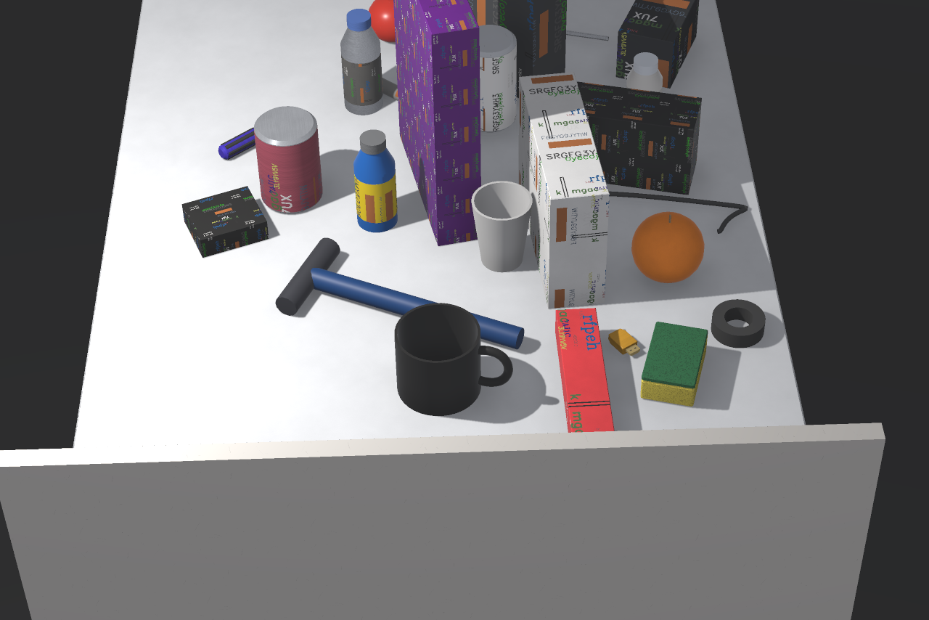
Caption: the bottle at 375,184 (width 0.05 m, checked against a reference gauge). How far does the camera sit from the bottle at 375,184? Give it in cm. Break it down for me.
Physical span ≈ 5.0 cm (as stated)
Edges: (355, 182), (396, 179)
Span in the image = √((396 − 355)² + (182 − 179)²) = 41 px
Focal length ≈ 1980 px
Depth = focal length × physical span ÷ span in the image = 1980 × 5.0 ÷ 41 = 241.5 cm
